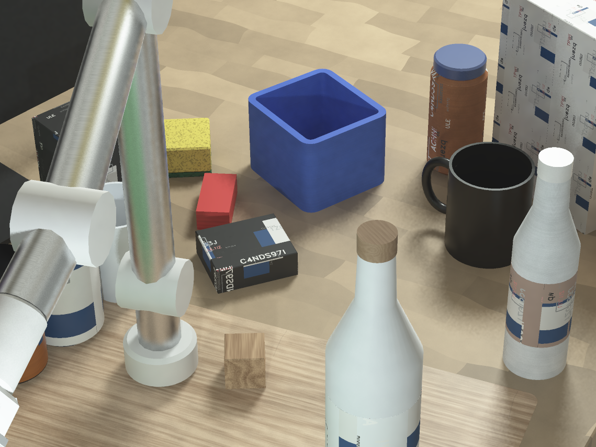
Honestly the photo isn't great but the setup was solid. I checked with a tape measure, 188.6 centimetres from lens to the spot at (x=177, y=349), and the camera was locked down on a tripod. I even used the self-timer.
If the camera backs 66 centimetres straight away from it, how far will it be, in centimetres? 254.6
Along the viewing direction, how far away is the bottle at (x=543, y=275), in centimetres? 180.5
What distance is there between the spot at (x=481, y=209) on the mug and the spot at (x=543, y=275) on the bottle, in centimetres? 23.9
